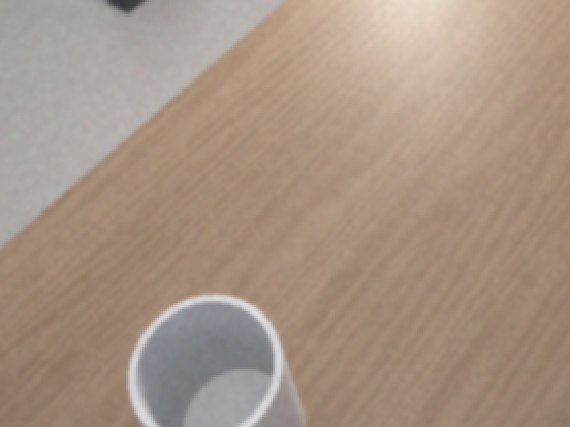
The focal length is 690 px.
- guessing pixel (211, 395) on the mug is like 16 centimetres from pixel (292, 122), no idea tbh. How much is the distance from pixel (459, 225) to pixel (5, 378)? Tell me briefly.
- Straight-line distance, pixel (459, 225) to pixel (5, 378): 28.7 centimetres.
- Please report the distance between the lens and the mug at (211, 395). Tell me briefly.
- The camera depth at the mug at (211, 395) is 38.7 centimetres.
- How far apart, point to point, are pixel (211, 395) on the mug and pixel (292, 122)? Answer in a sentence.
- A straight line from pixel (211, 395) on the mug to pixel (292, 122) would be 20.3 centimetres long.
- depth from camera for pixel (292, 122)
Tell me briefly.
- The z-distance from the camera to pixel (292, 122) is 49.7 centimetres.
